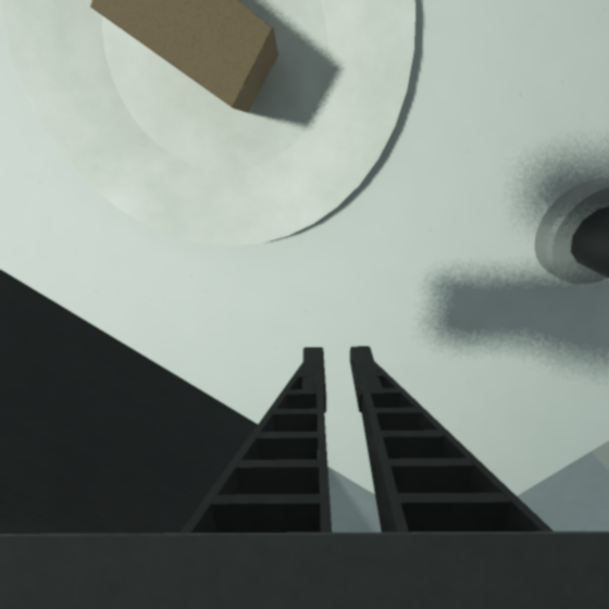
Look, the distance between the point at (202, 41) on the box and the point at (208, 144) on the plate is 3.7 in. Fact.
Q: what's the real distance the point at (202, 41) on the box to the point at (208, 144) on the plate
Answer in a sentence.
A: From the point at (202, 41) on the box to the point at (208, 144) on the plate it is 3.7 in.
